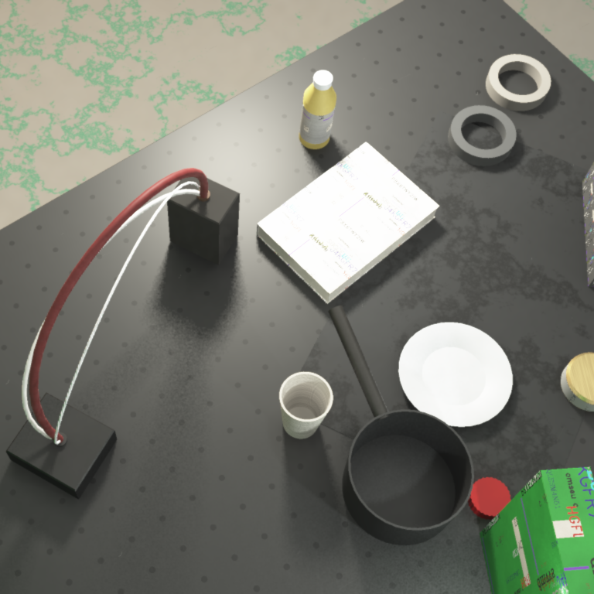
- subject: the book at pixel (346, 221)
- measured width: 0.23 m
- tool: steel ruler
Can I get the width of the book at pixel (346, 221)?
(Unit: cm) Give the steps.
Actual span ≈ 23.0 cm (your figure)
Answer: 23.0 cm
